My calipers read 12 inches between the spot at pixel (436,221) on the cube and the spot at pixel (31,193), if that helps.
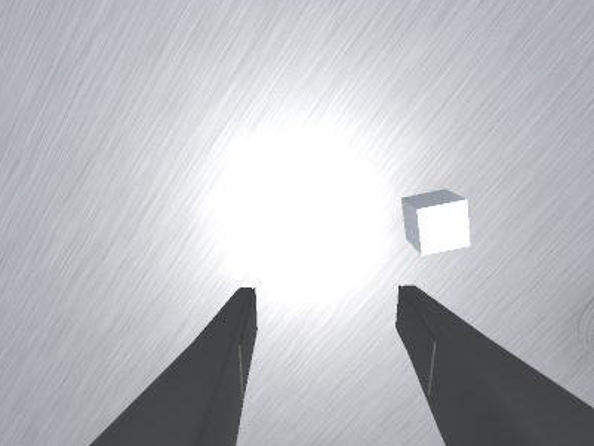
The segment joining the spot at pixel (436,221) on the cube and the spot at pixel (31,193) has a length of 12 inches.
